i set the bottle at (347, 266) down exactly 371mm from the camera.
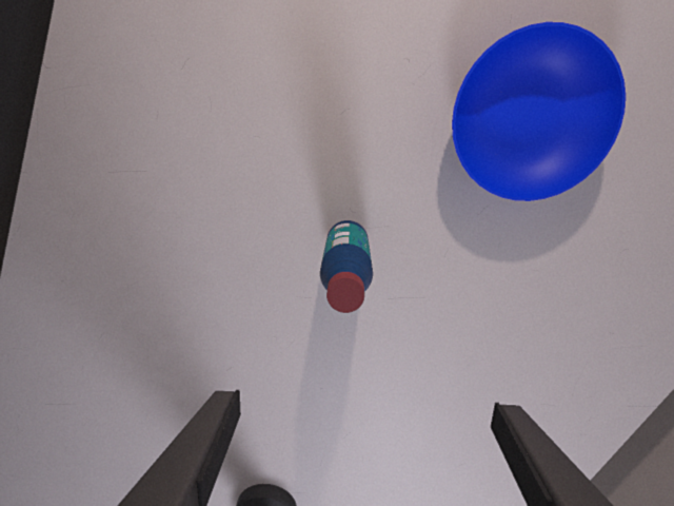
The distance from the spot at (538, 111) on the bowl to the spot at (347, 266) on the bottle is 298mm.
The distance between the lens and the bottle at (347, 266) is 371mm.
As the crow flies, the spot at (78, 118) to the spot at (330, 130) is 310mm.
